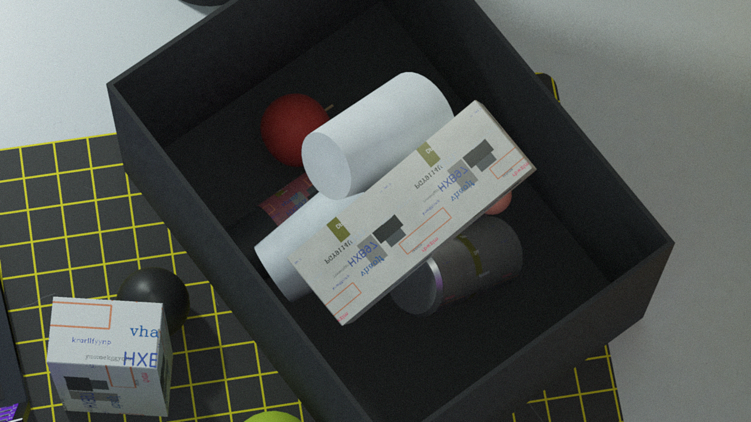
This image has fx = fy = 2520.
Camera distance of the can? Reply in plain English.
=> The can has a depth from the camera of 222 cm.
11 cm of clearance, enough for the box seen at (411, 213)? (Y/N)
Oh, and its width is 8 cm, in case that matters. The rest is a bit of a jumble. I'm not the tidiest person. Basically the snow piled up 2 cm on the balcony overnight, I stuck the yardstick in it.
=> Y.
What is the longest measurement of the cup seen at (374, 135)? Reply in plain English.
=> The overall length of the cup seen at (374, 135) works out to 14 cm.
